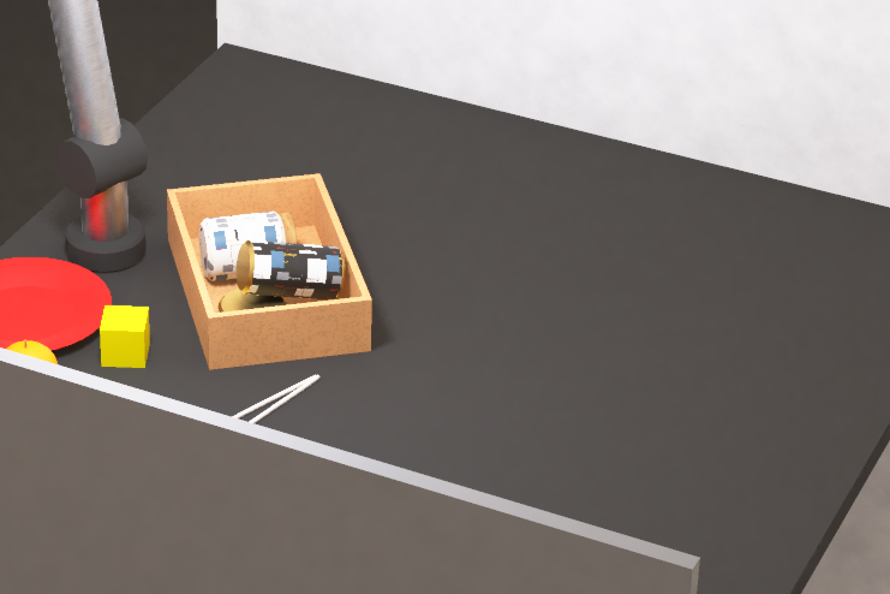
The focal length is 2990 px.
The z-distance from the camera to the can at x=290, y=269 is 3.64 metres.
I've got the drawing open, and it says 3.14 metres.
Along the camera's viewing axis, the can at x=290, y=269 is 3.14 metres out.
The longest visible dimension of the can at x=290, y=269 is 0.11 metres.
